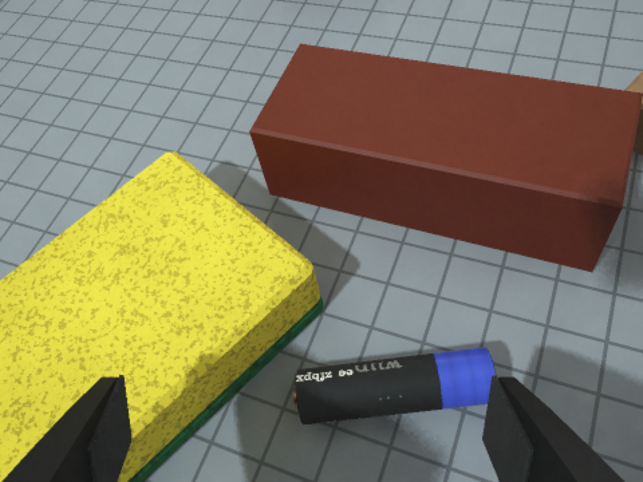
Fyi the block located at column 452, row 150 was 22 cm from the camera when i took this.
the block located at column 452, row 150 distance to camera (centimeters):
22
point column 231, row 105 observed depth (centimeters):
31.2
